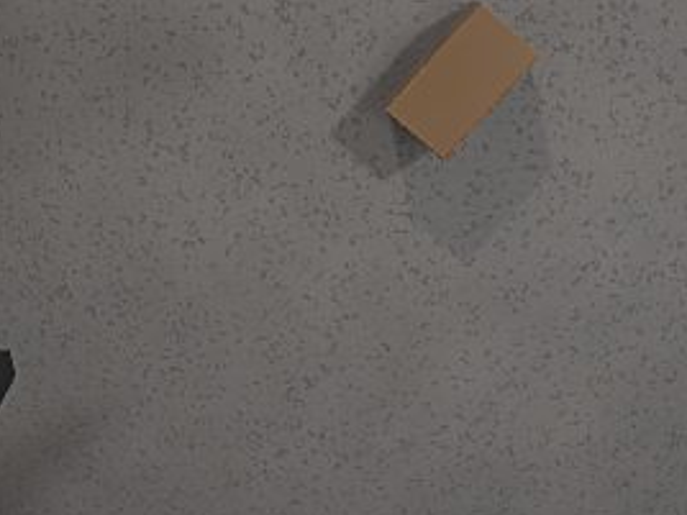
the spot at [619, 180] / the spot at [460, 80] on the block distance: 0.09 m
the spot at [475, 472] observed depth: 0.33 m
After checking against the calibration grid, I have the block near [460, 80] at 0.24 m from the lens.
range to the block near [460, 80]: 0.24 m
